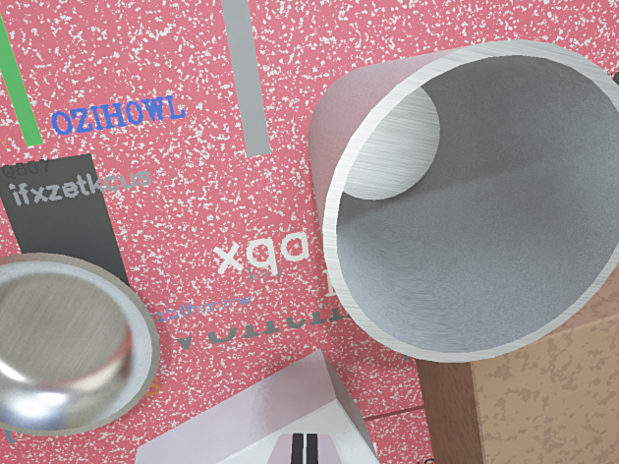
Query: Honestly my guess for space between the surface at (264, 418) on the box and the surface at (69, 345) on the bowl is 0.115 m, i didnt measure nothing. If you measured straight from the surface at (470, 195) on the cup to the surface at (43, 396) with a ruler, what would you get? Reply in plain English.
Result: Around 0.19 m.
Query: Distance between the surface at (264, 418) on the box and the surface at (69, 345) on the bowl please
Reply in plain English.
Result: About 0.086 m, straight-line.
